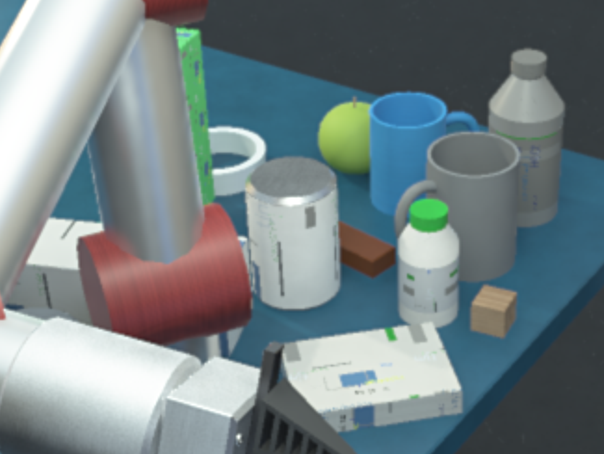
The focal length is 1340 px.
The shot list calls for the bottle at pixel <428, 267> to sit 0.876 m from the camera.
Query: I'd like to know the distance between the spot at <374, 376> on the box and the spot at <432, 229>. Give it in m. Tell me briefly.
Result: Straight line: 0.128 m.
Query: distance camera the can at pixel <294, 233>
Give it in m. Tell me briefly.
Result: Somewhere near 1.073 m.
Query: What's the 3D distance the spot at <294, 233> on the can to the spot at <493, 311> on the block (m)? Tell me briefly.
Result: Estimated: 0.17 m.
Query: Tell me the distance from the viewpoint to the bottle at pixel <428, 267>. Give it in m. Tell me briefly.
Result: The camera is 1.058 m from the bottle at pixel <428, 267>.
